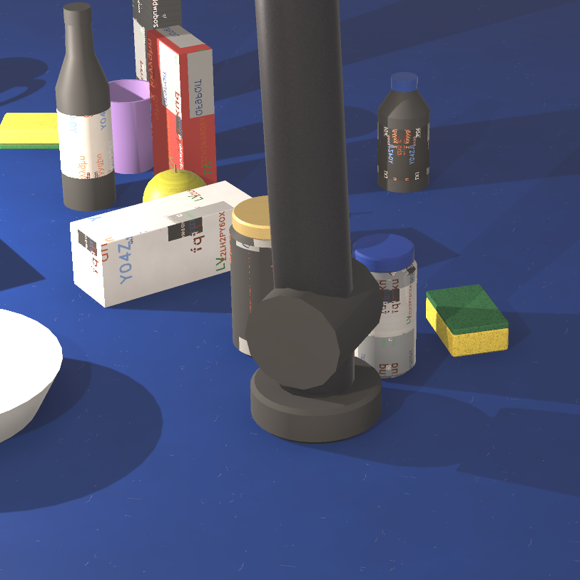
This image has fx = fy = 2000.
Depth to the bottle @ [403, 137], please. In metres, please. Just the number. 2.26
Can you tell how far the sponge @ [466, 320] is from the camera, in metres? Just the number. 1.94
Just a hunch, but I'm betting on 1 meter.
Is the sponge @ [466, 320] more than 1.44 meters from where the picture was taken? yes
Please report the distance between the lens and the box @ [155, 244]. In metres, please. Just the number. 2.05
